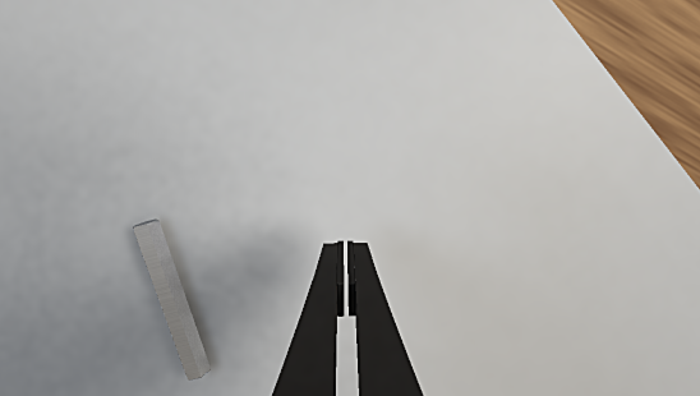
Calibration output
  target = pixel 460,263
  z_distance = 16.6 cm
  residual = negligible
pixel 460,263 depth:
16.6 cm.
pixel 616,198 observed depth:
16.2 cm.
